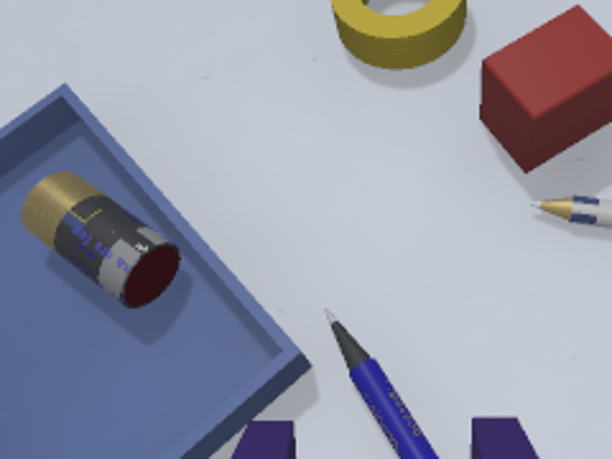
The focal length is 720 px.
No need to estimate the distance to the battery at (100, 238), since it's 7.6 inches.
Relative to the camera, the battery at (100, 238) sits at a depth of 7.6 inches.
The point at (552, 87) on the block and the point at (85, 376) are 5.6 inches apart.
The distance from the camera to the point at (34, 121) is 8.9 inches.
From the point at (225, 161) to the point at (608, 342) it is 4.8 inches.
